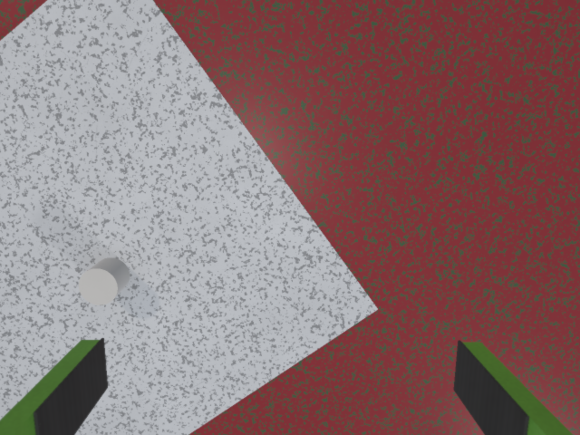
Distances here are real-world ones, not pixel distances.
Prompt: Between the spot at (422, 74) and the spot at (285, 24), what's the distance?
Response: 9.5 cm.

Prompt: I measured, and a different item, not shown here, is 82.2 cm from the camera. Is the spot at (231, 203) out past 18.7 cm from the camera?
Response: Yep.

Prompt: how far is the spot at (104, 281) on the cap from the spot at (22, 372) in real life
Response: 11.5 cm.

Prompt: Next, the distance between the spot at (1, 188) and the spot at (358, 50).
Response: 25.6 cm.

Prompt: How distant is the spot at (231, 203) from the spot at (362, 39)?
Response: 13.7 cm.

